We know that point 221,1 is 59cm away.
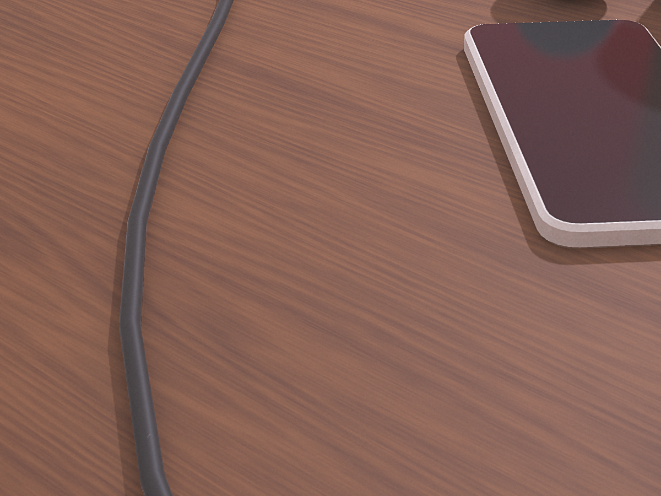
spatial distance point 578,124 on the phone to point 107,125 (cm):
20
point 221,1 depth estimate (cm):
59
